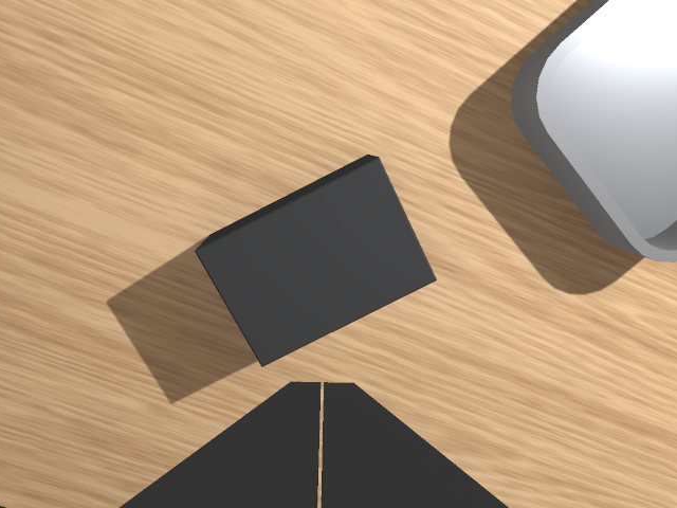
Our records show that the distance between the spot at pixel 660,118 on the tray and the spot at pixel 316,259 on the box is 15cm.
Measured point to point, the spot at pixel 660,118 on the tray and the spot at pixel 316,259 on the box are 15cm apart.
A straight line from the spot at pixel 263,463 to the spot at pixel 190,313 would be 17cm long.
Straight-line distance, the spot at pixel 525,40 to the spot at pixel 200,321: 17cm.
